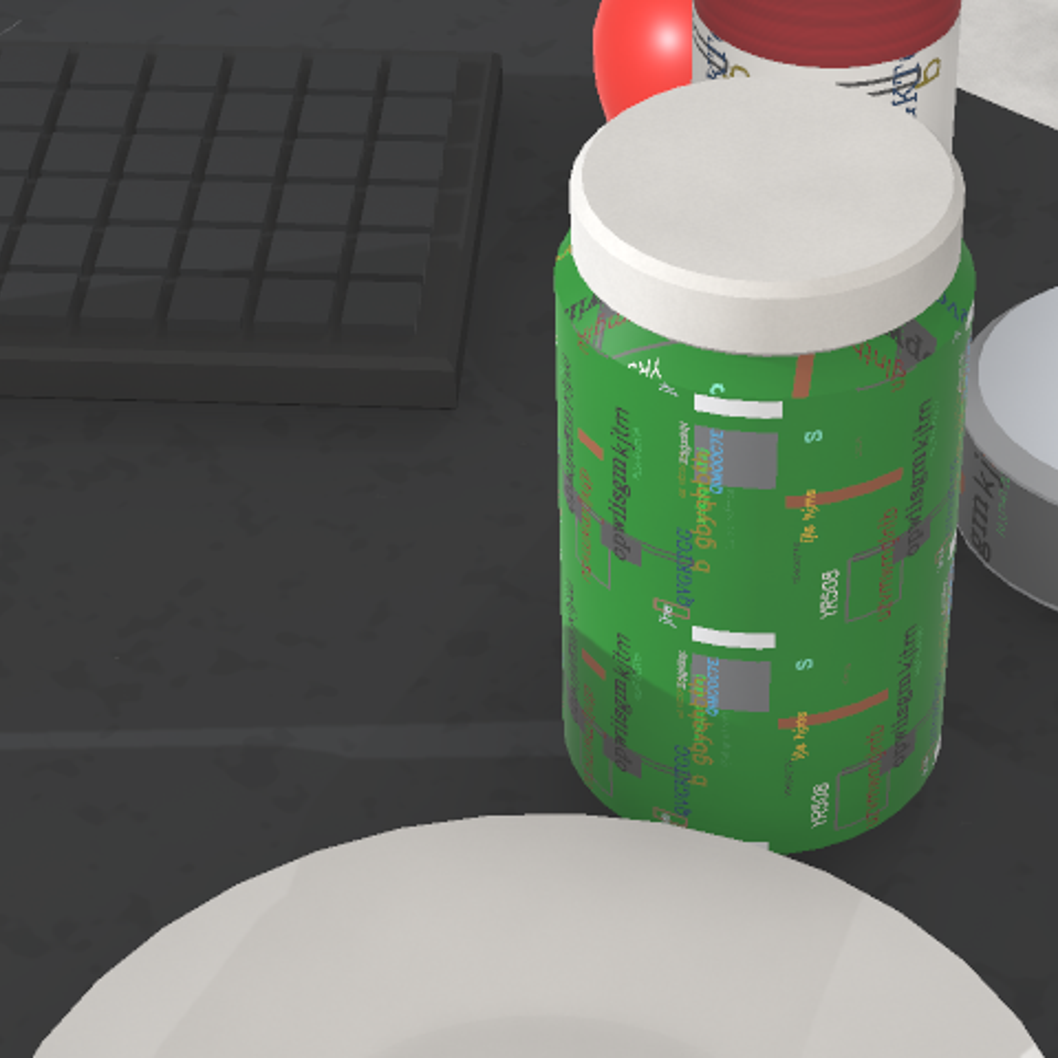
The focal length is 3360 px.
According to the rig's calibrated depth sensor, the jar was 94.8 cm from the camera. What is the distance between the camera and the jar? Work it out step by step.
Distance ≈ 94.8 cm (from the question)
No estimate is needed, so the answer is 94.8 cm.
